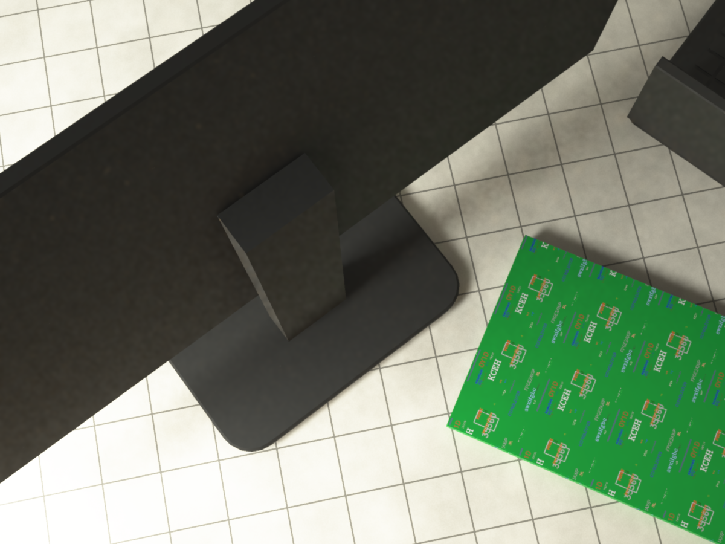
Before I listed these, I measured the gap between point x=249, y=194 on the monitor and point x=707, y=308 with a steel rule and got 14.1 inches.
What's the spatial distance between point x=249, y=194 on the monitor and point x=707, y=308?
14.1 inches
